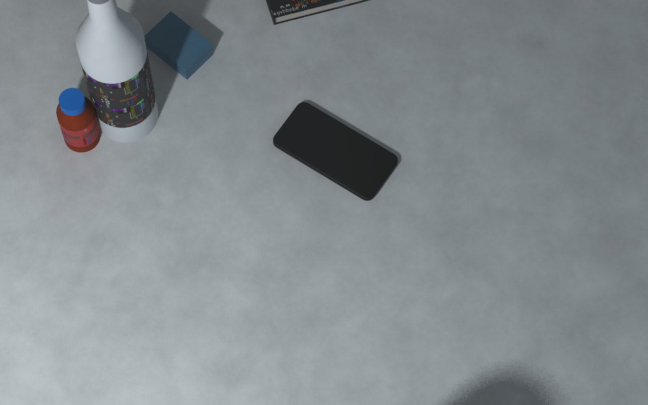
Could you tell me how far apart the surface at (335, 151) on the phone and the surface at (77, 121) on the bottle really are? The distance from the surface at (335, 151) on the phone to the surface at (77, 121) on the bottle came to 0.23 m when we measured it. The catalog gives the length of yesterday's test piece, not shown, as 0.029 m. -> 0.23 m.
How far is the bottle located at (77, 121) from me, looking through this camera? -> 1.42 m.
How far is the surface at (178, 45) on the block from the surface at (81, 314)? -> 0.27 m.
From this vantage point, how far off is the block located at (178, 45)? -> 1.49 m.
